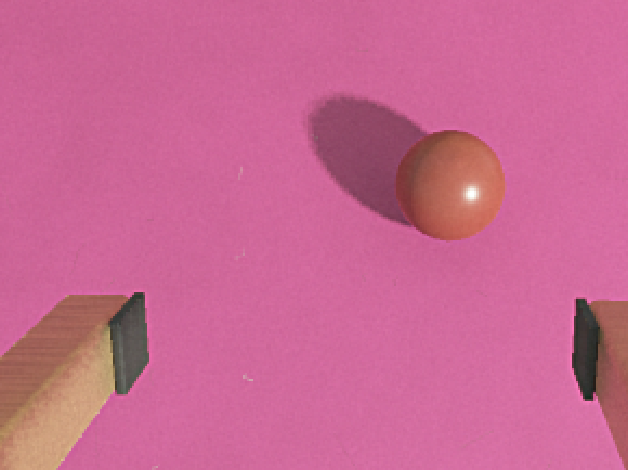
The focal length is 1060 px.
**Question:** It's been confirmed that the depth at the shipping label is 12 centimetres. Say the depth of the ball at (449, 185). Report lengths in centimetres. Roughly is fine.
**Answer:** approximately 39 centimetres

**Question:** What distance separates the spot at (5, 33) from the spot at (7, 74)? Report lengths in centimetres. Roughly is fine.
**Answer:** approximately 2 centimetres

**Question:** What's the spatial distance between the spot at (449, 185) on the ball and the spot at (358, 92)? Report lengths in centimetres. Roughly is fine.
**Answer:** approximately 8 centimetres

